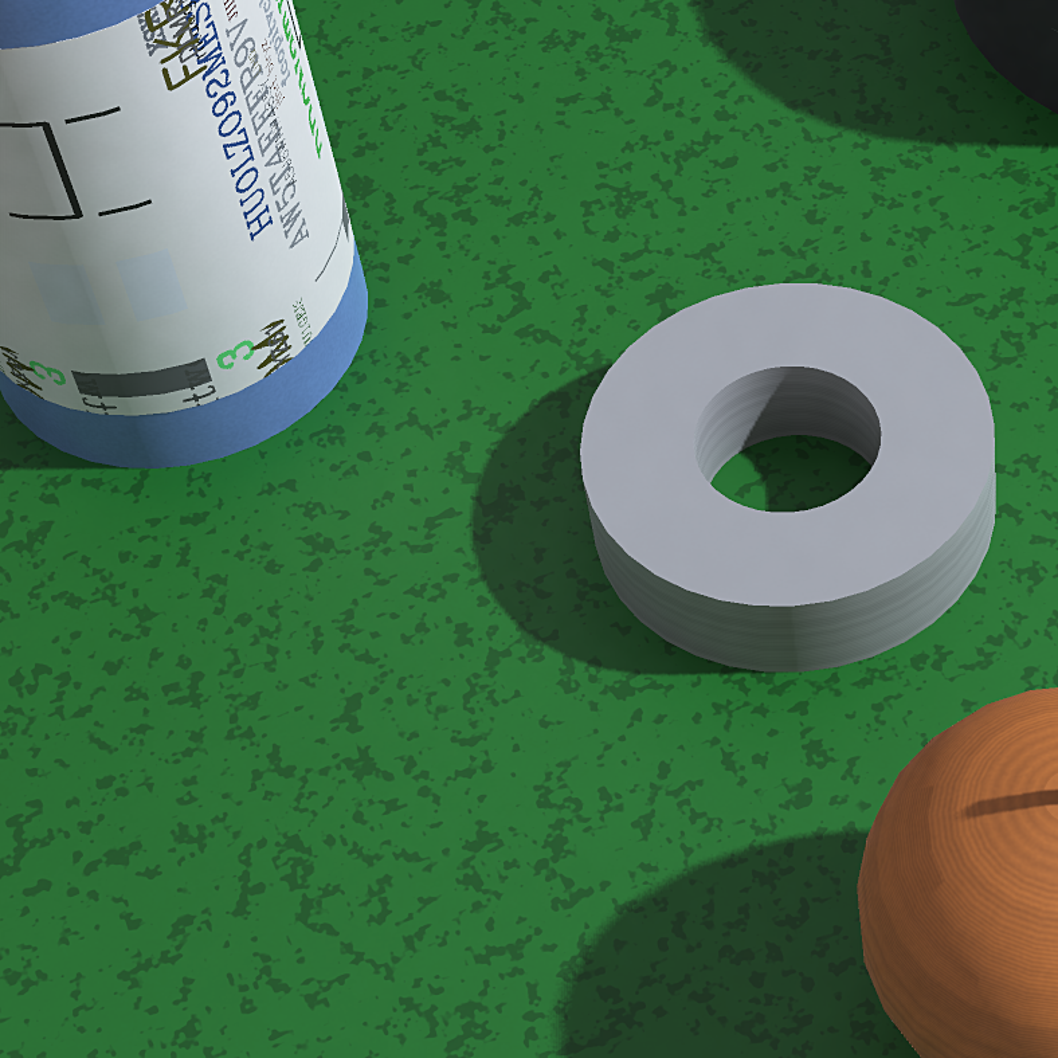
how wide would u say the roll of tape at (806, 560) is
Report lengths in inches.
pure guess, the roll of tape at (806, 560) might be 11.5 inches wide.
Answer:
About 2.7 inches.
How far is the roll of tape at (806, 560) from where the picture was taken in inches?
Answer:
About 19.7 inches.
